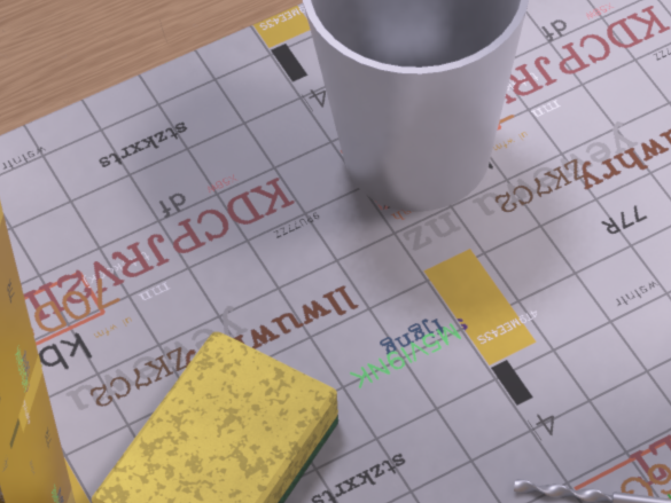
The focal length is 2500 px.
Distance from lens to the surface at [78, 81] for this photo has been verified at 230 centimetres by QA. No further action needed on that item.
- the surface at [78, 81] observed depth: 230 centimetres
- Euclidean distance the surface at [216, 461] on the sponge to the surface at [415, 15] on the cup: 25.5 centimetres
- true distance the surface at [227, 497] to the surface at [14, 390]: 15.4 centimetres
